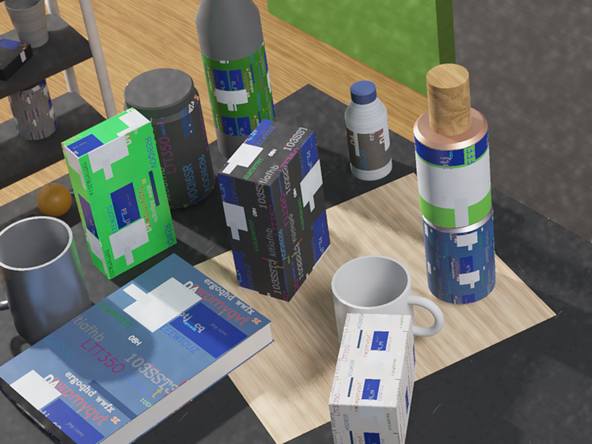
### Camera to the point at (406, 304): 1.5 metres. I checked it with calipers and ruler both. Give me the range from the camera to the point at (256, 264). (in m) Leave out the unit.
1.59

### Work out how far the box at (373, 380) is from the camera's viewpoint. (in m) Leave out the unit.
1.41

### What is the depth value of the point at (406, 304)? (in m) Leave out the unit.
1.5

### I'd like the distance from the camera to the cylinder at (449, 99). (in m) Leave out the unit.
1.42

